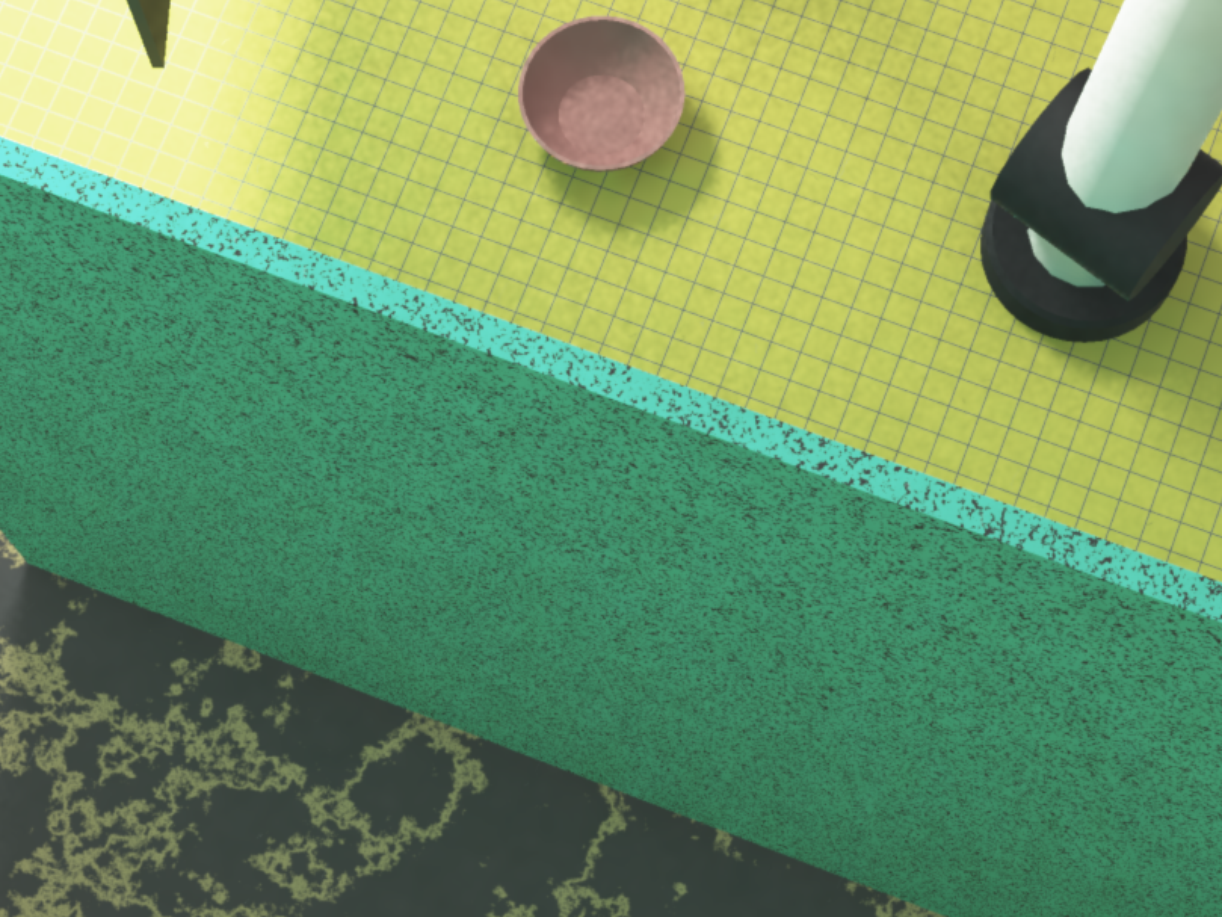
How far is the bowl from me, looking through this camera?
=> Approx. 1.85 meters.
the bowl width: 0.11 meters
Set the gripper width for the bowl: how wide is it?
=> 0.11 meters.
